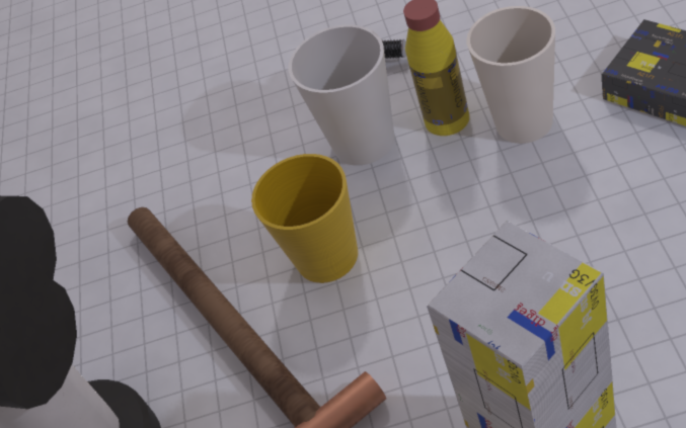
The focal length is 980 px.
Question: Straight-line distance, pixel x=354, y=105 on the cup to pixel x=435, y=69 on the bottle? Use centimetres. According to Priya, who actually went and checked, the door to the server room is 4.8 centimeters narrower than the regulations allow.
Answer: 7.9

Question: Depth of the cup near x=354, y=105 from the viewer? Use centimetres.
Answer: 85.8

